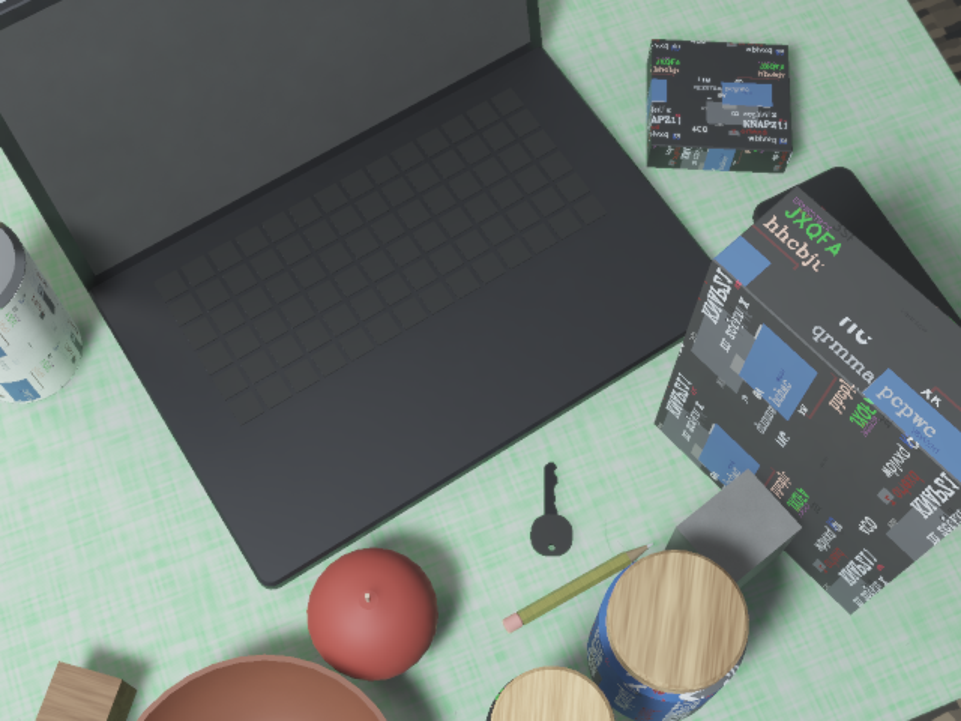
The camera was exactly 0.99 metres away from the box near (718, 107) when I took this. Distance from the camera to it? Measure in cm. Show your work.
Distance from the camera ≈ 99.0 cm (your figure)
There's nothing to calculate: the depth is 99.0 cm.
